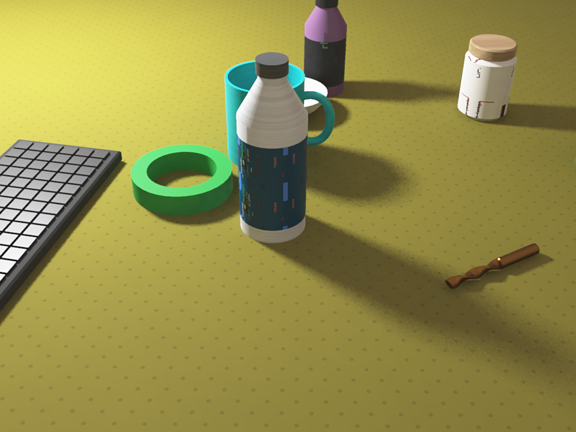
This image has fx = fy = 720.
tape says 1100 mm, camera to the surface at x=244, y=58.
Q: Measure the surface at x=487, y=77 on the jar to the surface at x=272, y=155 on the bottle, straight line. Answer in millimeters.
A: 374
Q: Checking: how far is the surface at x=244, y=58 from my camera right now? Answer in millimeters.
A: 1100
